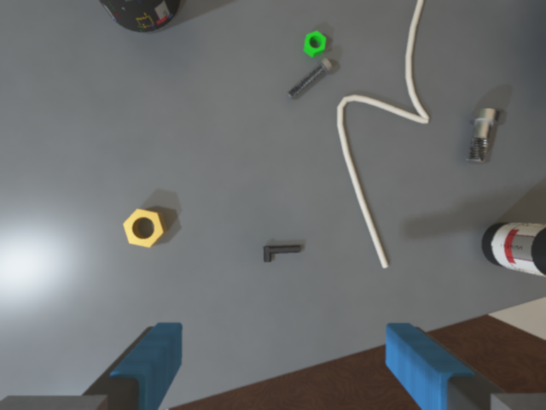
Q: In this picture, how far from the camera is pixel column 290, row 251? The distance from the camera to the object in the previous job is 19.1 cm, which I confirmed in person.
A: 33.3 cm.
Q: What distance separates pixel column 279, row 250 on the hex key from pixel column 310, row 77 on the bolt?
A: 17.1 cm.
